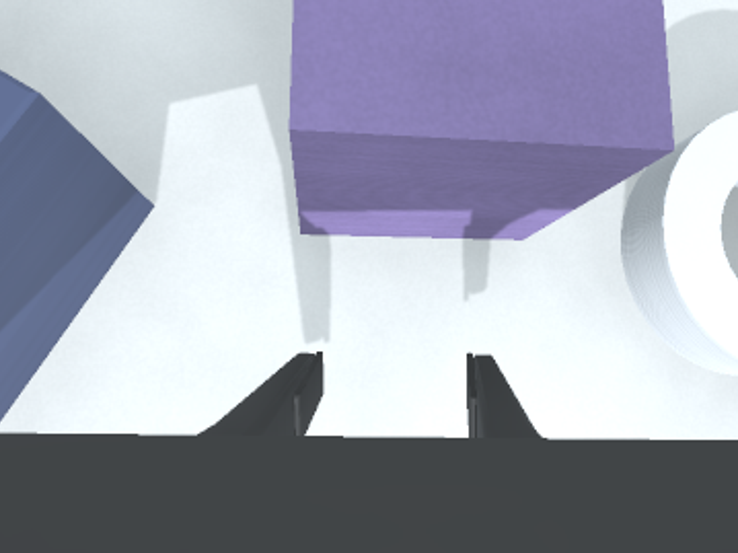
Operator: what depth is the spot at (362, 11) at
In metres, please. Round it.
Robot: ~0.08 m
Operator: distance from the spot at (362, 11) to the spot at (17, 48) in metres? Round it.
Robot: ~0.09 m
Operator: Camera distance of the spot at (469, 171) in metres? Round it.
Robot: ~0.09 m
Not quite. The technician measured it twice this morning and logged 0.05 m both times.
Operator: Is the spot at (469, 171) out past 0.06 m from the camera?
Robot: No
